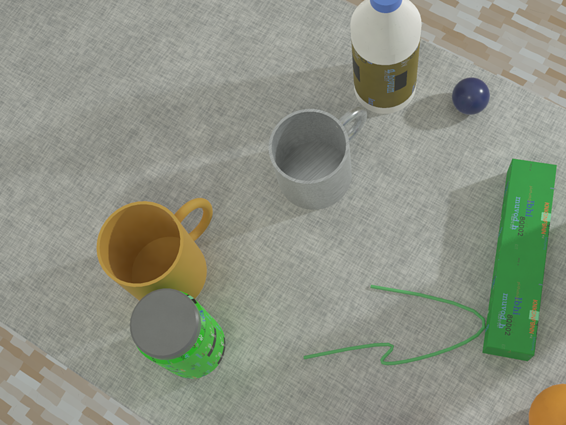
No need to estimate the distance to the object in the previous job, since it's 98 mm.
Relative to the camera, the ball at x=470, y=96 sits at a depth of 880 mm.
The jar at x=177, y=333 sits 740 mm from the camera.
